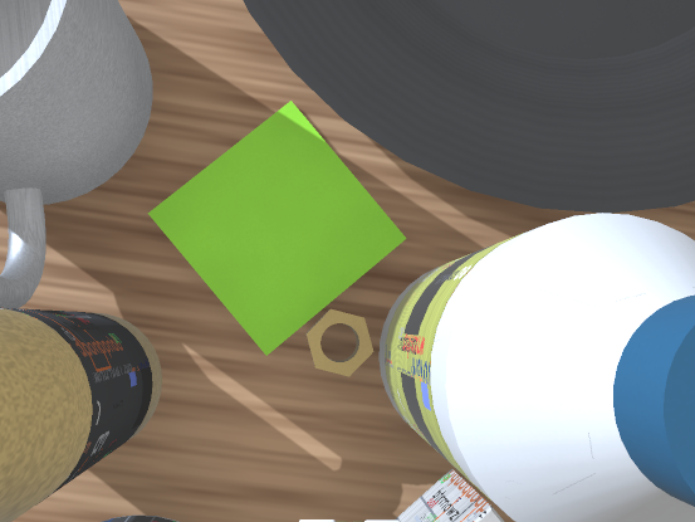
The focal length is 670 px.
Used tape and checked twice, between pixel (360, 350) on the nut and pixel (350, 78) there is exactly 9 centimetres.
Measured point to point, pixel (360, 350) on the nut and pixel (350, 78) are 9 centimetres apart.
